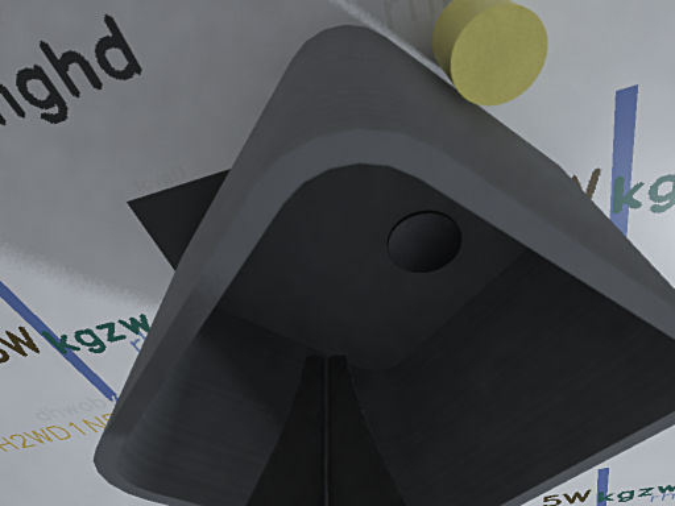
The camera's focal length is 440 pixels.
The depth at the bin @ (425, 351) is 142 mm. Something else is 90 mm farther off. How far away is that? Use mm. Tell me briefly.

Going by the figure you gave, it's 232 mm.

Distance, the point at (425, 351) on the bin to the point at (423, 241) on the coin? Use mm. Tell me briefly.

It comes to 41 mm.

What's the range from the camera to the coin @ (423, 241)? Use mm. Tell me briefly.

The depth is 119 mm.

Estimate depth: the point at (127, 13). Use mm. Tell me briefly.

The depth is 90 mm.

